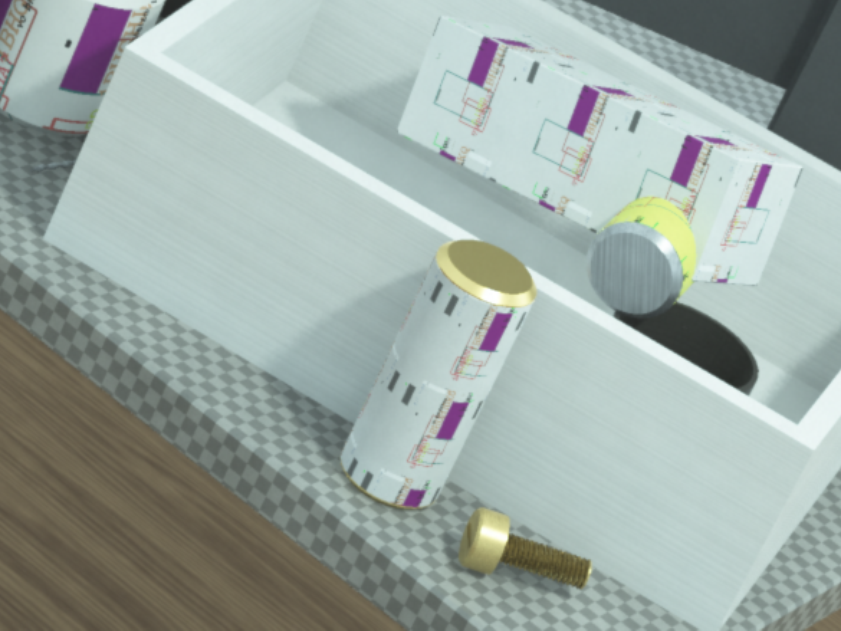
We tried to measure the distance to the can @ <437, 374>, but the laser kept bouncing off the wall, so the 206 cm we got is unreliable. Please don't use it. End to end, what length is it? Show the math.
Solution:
Distance from the camera ~ 219.5 cm
Opposite edges: (375, 500), (499, 247)
Span in the image = sqrt((499 - 375)**2 + (500 - 247)**2) = 282 px
Focal length ~ 4470 px
Real span = distance from the camera * span in the image / focal length = 219.5 * 282 / 4470 = 13.8 cm
